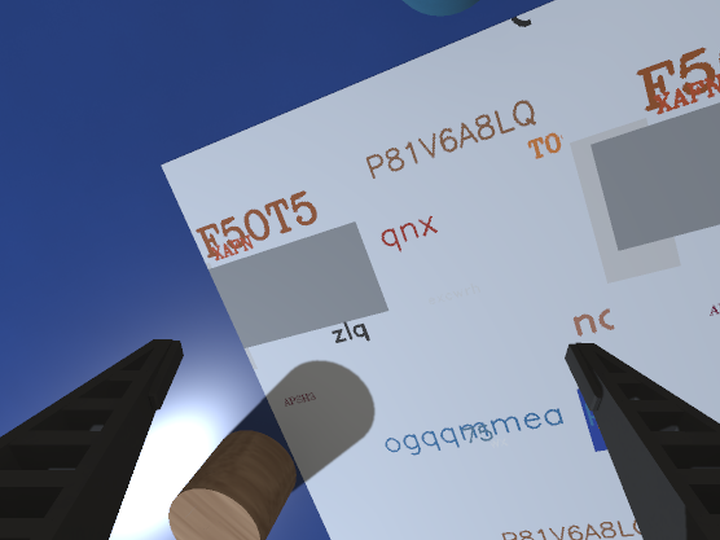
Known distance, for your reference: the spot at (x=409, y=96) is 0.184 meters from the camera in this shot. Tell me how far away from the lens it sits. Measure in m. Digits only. 0.184
